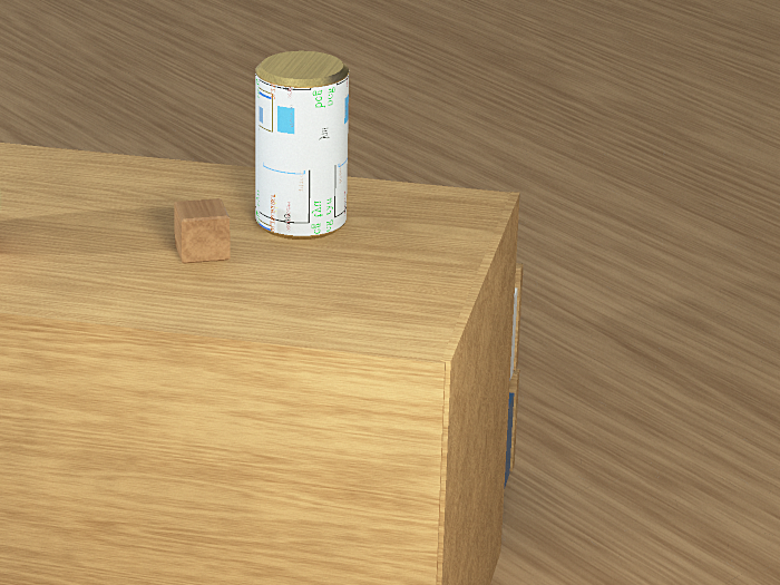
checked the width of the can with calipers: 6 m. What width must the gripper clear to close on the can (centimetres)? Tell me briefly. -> About 6 cm, going by the photo. Is 6 m a typo?
